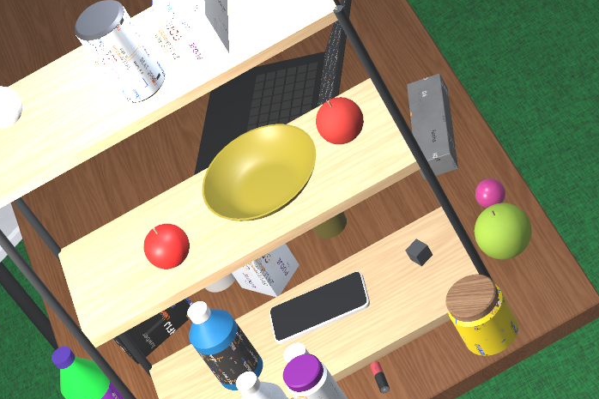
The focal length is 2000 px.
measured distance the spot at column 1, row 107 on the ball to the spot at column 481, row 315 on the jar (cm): 70
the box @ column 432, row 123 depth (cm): 304
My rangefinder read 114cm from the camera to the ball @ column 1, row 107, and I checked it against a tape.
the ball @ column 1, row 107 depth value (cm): 114
